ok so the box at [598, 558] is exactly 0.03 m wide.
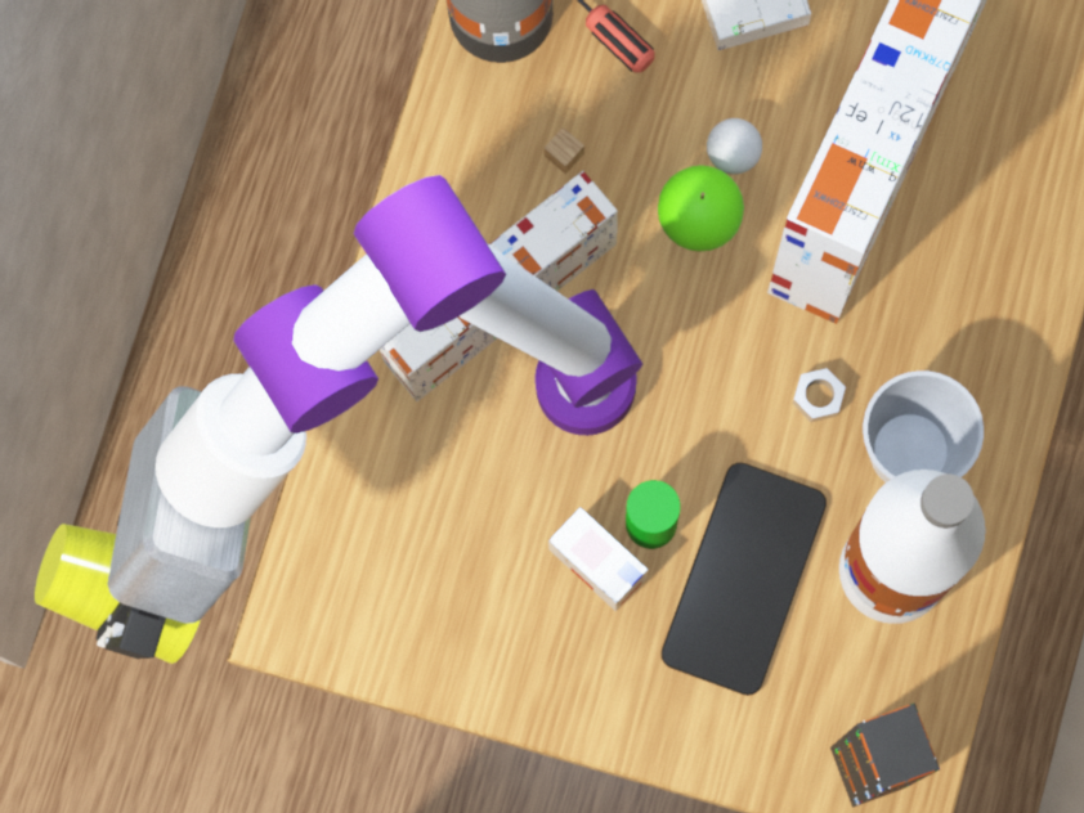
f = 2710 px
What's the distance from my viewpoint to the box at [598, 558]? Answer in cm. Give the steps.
Actual span = 3.0 cm (as stated)
Endpoints: (579, 578), (615, 539)
Apparent span = sqrt((615 - 579)**2 + (578 - 539)**2) = 53 px
Depth = focal length * actual span / apparent span = 2710 * 3.0 / 53 = 153.4 cm
